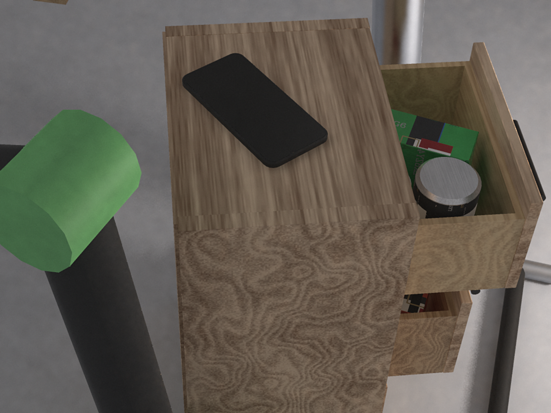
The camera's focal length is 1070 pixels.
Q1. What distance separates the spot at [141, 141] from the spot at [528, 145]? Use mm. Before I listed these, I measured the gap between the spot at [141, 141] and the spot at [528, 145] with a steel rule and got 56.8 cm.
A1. 568 mm

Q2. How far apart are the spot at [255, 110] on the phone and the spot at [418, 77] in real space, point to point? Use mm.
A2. Around 213 mm

